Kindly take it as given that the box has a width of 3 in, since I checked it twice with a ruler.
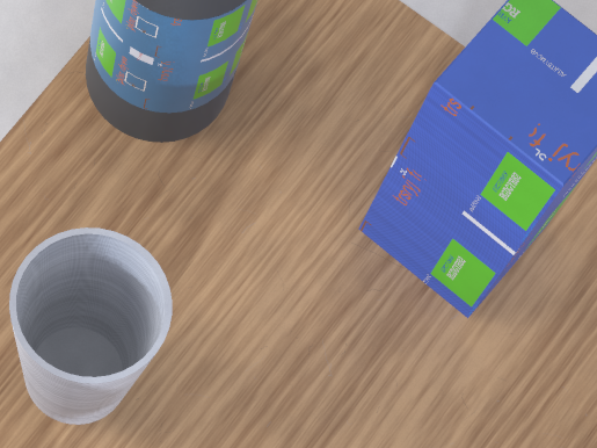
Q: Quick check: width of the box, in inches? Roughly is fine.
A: That's given as 3 in.
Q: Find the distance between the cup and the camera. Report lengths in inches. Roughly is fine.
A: 46 in.
